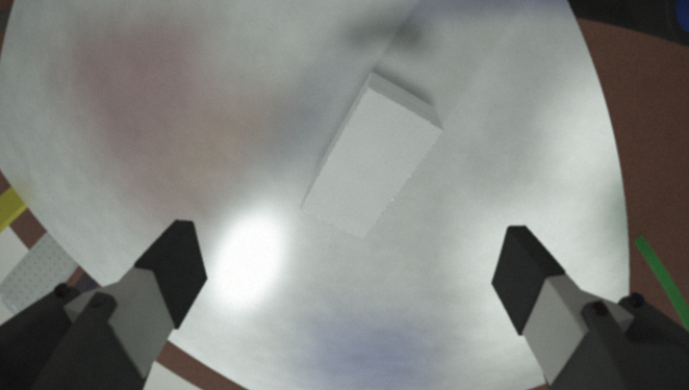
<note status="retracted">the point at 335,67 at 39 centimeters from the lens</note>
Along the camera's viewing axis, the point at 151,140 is 36.5 centimeters out.
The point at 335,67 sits 29 centimeters from the camera.
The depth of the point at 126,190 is 42.4 centimeters.
